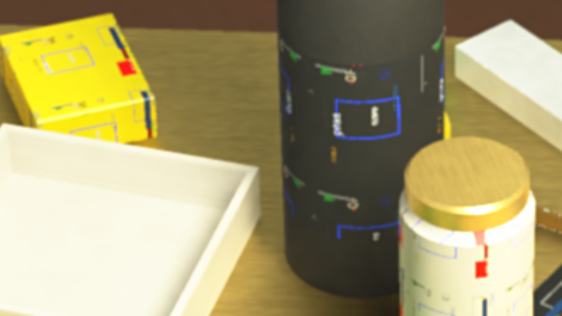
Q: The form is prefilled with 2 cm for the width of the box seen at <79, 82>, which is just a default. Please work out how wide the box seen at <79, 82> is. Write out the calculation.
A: Distance ≈ 189.4 cm
Endpoints: (12, 99), (140, 73)
Size in pixels = √((140 − 12)² + (99 − 73)²) = 131 px
Focal length ≈ 3290 px
Physical size = distance × size in pixels ÷ focal length = 189.4 × 131 ÷ 3290 = 7.5 cm
